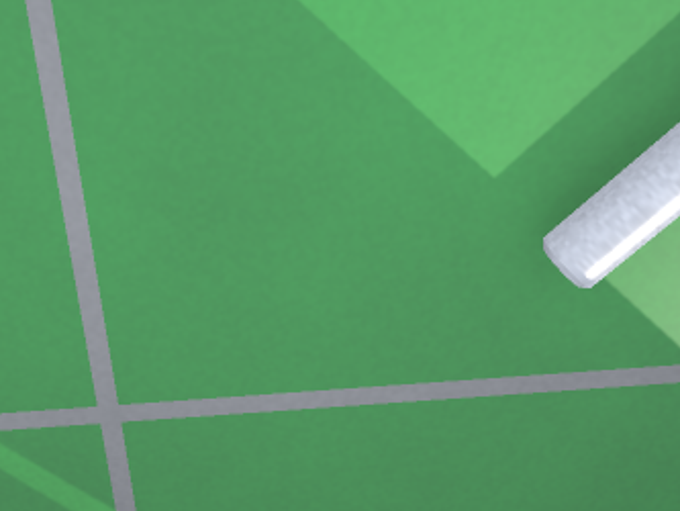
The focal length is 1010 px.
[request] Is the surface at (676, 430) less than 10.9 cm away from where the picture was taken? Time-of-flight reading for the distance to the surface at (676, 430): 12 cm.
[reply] nope
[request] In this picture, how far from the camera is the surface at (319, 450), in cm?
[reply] Depth: 11.7 cm.
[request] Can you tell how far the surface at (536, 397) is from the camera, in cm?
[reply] 11.6 cm.
